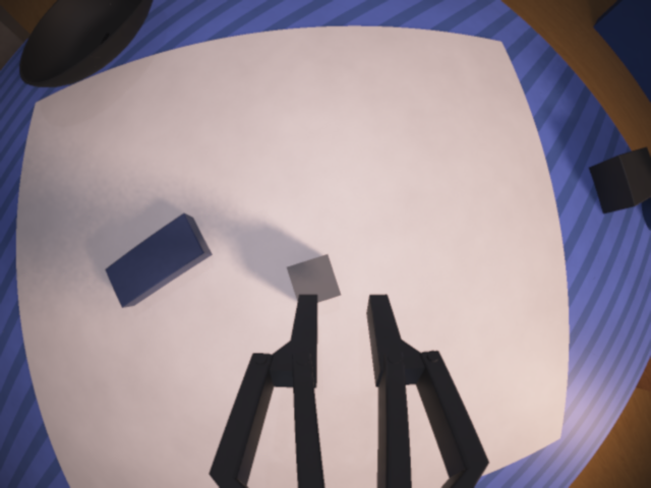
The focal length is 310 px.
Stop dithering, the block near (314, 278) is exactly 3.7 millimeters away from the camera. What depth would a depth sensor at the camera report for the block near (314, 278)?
That 3.7 millimeters doesn't fit this picture. I'd estimate 161 millimeters.

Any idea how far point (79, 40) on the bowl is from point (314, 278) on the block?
Approximately 328 millimeters

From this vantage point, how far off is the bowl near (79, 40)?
Approximately 187 millimeters

